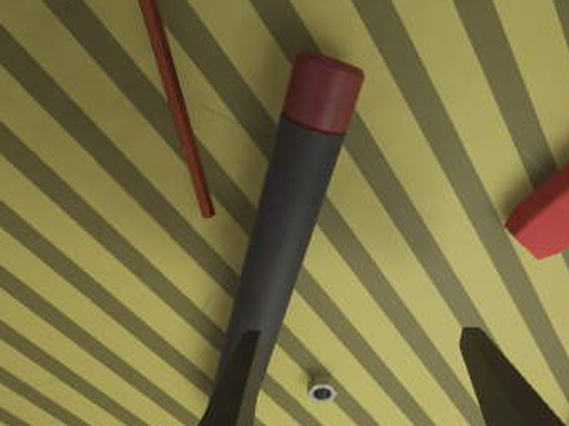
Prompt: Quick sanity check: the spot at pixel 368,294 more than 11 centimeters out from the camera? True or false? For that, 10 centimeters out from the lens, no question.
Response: False

